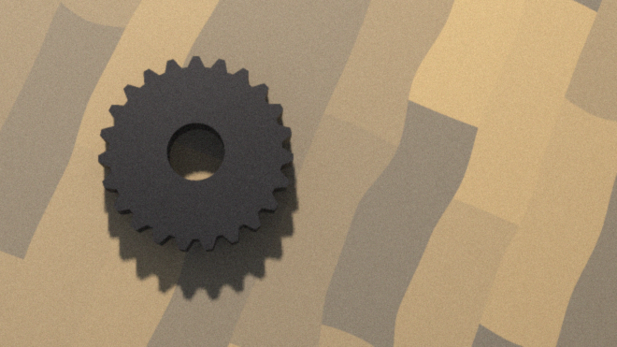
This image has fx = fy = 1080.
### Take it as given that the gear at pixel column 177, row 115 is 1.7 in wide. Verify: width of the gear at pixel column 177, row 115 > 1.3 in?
yes

